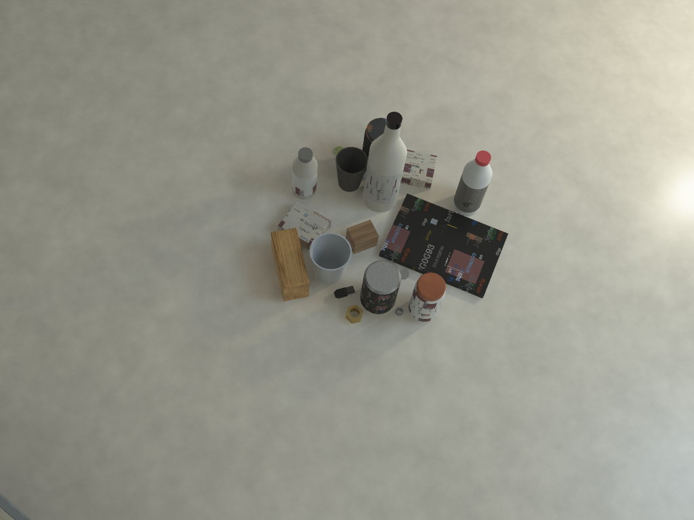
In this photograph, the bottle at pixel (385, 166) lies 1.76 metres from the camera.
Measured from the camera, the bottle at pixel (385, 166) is 1.76 metres away.
